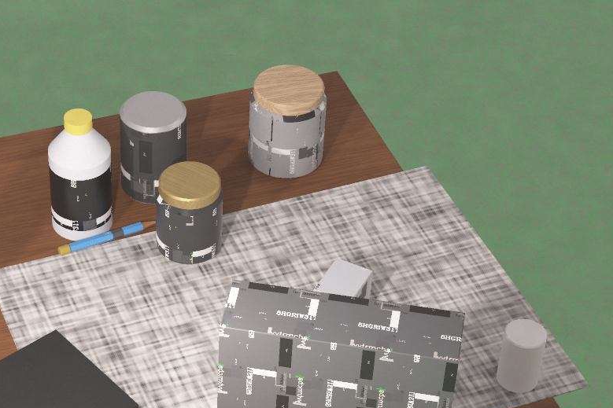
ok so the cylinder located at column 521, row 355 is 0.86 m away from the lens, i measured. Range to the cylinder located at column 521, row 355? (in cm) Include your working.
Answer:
Depth = 86.0 cm, as given
So the depth is 86.0 cm.
